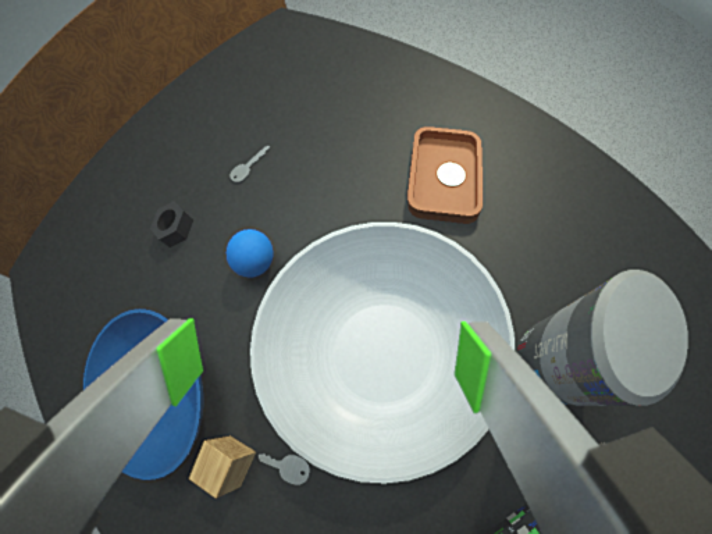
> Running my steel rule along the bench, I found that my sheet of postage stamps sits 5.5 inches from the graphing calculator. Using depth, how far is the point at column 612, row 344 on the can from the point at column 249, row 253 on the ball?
Straight line: 9.5 inches.
